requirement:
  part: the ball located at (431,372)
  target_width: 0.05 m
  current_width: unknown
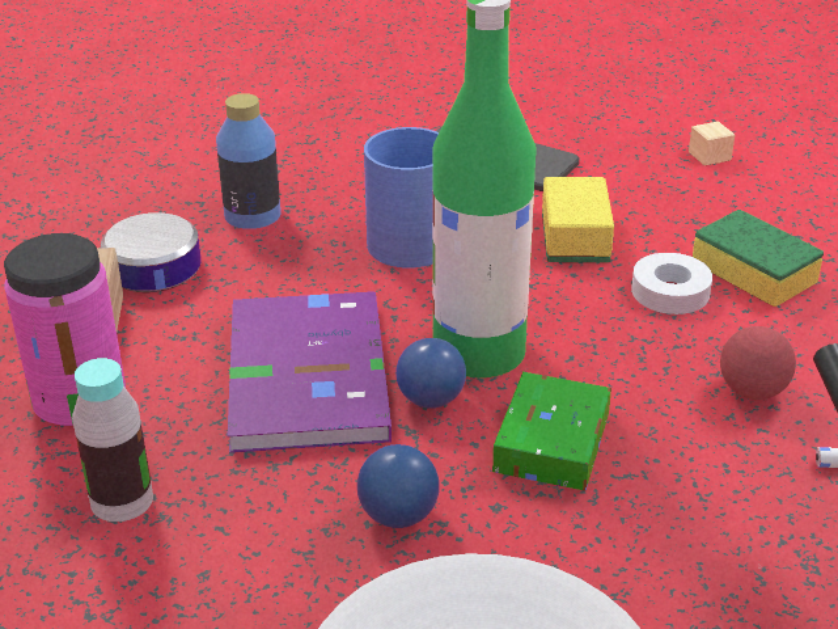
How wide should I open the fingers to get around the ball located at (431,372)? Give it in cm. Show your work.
Depth ≈ 97.7 cm
Edges: (396, 373), (465, 373)
Size in pixels = 465 - 396 = 69 px
Focal length ≈ 1290 px
Physical size = depth · size in pixels / focal length = 97.7 · 69 / 1290 = 5.2 cm
